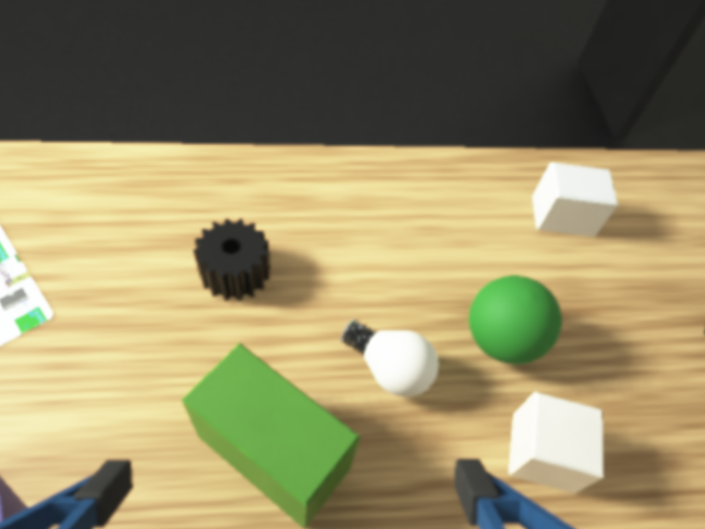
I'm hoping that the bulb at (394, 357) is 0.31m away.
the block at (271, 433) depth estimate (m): 0.192
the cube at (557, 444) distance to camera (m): 0.217
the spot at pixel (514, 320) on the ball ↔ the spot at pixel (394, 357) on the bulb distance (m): 0.056
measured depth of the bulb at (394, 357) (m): 0.235
